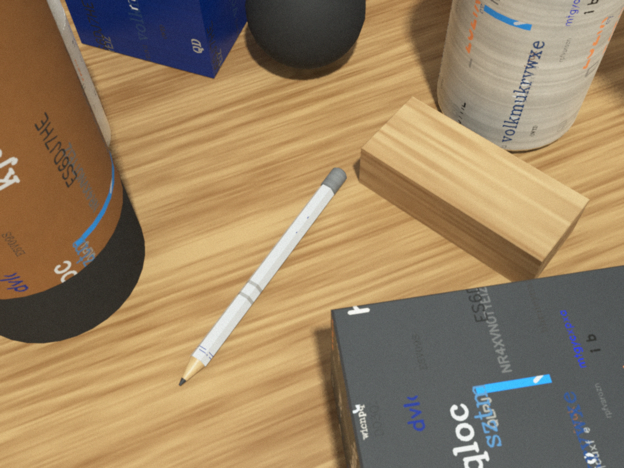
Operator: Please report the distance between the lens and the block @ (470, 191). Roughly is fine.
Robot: 30 centimeters
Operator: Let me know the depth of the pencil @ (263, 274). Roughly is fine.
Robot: 30 centimeters
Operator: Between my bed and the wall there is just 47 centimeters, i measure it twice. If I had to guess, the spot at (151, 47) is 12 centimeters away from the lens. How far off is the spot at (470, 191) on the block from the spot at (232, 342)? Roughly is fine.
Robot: 11 centimeters
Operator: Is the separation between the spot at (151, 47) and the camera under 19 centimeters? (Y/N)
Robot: N
